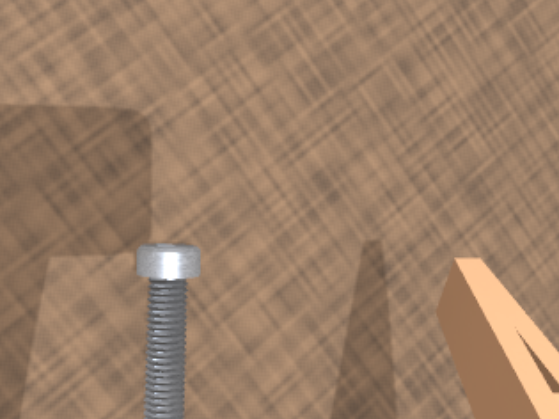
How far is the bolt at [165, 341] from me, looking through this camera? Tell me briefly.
Estimated at 11 cm.
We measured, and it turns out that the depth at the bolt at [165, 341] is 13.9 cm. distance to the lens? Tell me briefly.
13.9 cm from the camera.
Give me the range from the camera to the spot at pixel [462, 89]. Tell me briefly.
18.3 cm.
